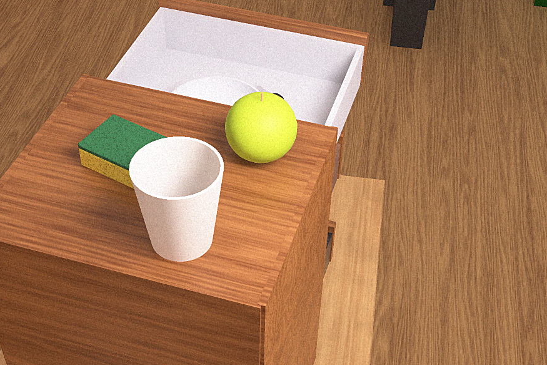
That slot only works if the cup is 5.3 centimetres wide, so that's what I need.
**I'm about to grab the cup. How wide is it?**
7.9 centimetres

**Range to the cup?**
87.7 centimetres

